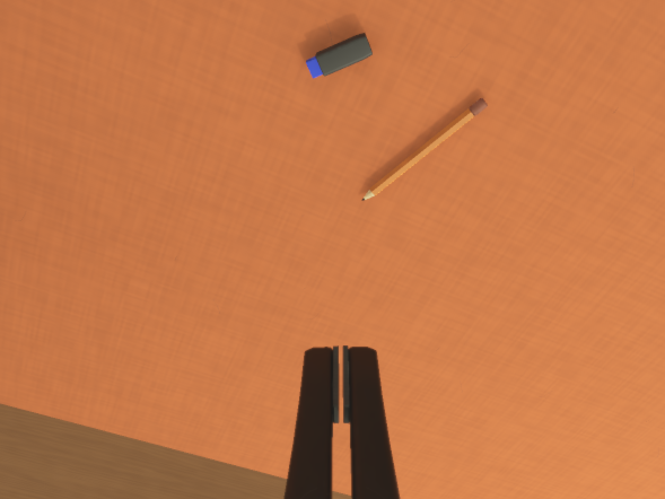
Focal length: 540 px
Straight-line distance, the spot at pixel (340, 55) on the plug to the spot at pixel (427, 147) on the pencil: 9 cm.
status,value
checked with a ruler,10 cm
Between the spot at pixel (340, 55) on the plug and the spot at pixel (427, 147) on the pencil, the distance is 10 cm.
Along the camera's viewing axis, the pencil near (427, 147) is 43 cm out.
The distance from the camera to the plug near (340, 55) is 38 cm.
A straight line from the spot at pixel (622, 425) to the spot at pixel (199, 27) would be 61 cm long.
